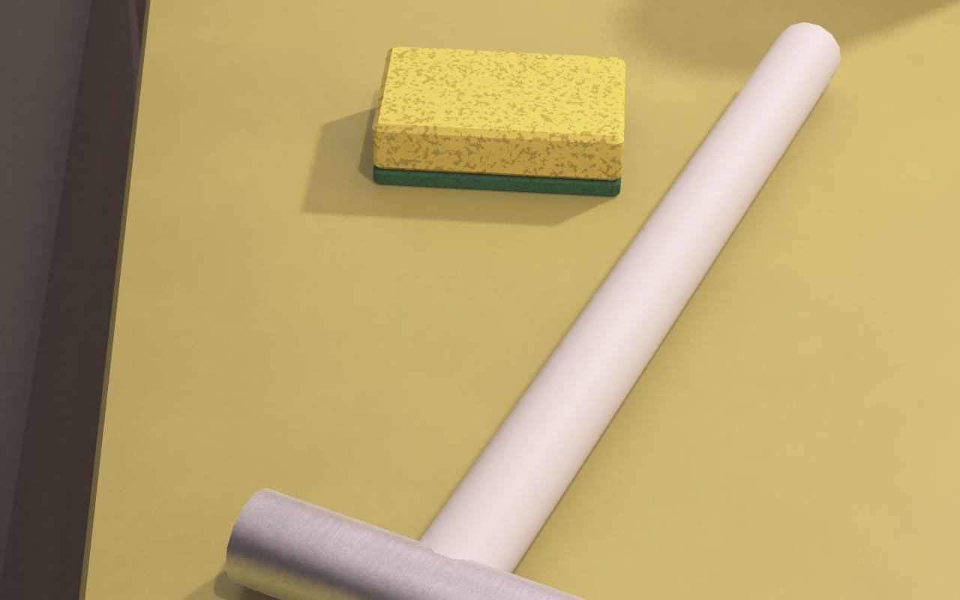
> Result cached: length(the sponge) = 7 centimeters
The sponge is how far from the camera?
roughly 57 centimeters
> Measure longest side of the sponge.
7 centimeters
